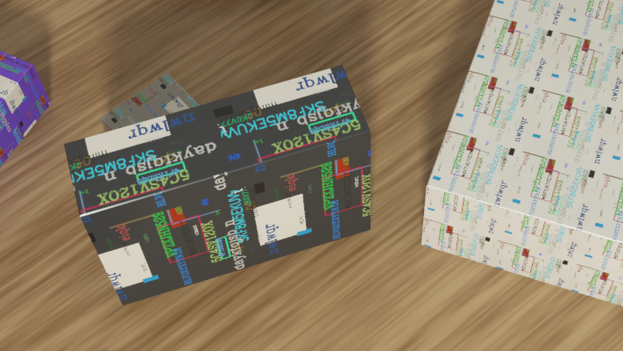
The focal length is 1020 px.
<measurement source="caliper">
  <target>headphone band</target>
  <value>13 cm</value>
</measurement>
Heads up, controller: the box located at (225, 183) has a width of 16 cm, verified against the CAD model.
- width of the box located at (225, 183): 16 cm
